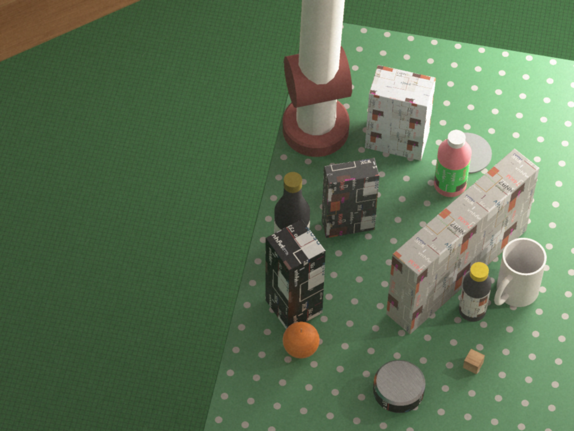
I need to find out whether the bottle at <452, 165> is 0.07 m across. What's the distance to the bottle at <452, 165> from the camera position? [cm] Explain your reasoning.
True span ~ 5.6 cm
Edge pixels: (437, 161), (469, 165)
Apparent span = sqrt((469 - 437)**2 + (165 - 161)**2) = 32 px
Focal length ~ 1960 px
Distance = focal length * true span / apparent span = 1960 * 5.6 / 32 = 343.0 cm
